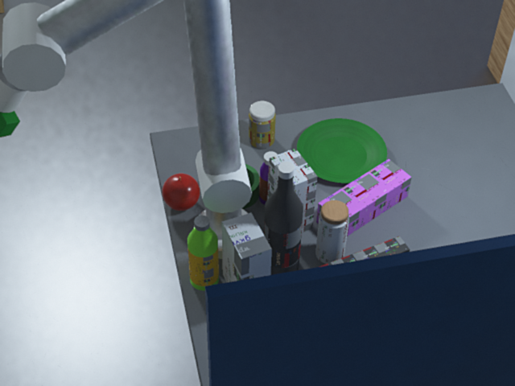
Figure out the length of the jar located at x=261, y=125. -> 0.11 metres.
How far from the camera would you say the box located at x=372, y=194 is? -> 2.03 metres.
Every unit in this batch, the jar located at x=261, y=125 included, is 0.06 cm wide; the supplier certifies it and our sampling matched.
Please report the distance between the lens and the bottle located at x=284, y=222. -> 1.81 metres.
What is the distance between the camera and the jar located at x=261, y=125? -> 2.14 metres.
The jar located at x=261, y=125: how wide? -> About 0.06 metres, going by the photo. Is 0.06 cm a typo?
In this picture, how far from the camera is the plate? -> 2.2 metres.
